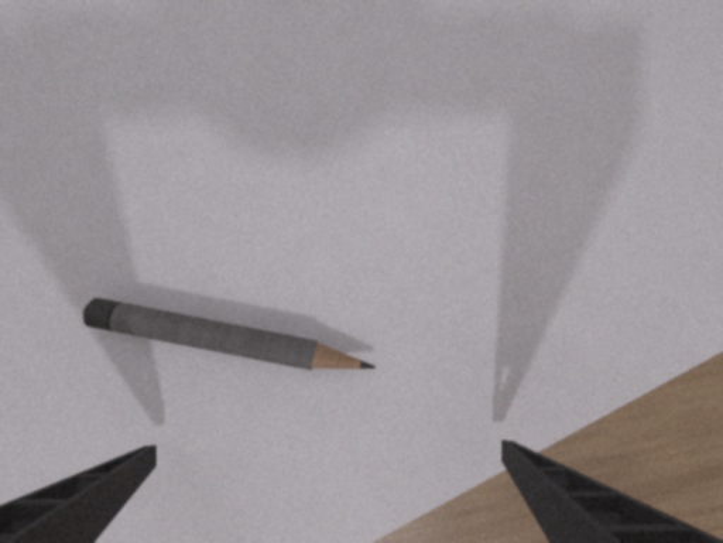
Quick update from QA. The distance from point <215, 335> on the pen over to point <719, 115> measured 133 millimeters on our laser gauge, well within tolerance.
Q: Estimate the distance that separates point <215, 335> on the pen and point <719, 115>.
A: 133 millimeters
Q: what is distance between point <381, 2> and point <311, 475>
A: Straight line: 118 millimeters.
